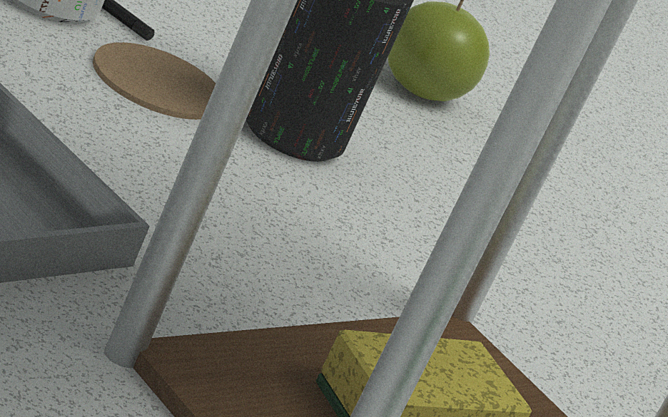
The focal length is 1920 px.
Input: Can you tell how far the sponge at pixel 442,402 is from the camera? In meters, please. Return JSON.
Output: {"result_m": 0.945}
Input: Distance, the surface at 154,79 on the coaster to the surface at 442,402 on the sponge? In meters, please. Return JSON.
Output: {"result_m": 0.383}
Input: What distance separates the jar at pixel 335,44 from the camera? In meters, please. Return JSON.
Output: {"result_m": 1.189}
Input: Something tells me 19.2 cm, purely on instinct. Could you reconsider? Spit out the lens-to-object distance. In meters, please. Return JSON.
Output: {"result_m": 1.189}
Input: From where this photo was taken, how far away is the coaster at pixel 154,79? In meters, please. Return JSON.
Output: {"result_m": 1.239}
